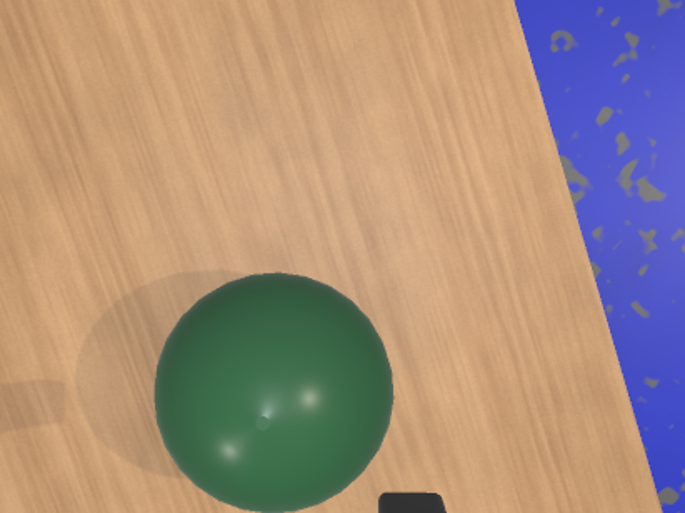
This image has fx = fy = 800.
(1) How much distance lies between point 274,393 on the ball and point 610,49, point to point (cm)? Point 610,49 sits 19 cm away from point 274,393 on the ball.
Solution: It's 19 centimetres.
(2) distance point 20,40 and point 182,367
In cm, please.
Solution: 15.2 centimetres
